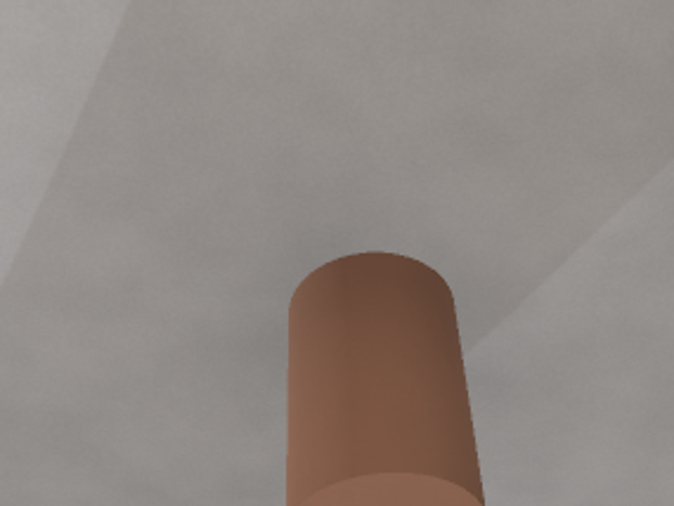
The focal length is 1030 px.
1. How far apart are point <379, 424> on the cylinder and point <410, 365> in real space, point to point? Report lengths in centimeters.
~1.7 centimeters
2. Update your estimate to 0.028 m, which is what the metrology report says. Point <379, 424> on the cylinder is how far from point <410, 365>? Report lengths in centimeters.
2.8 centimeters
